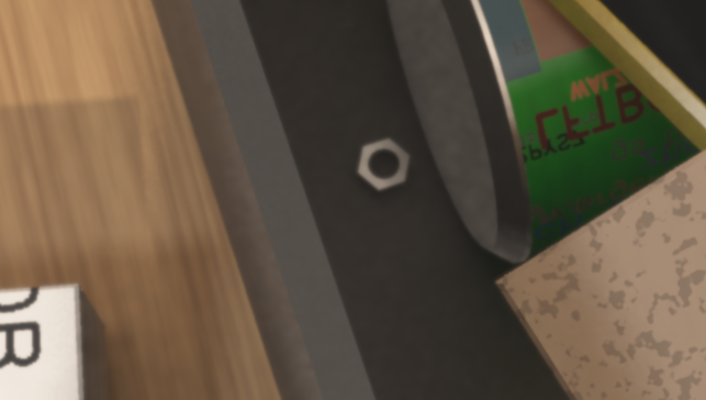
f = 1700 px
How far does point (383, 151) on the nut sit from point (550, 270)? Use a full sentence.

The vector from point (383, 151) on the nut to point (550, 270) has a length of 5 inches.

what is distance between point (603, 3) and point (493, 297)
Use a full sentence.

The distance from point (603, 3) to point (493, 297) is 3.5 inches.

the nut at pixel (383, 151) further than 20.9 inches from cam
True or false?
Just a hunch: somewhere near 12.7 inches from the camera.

false

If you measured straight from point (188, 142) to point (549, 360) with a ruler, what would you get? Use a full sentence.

The straight-line distance between point (188, 142) and point (549, 360) is 5.8 inches.

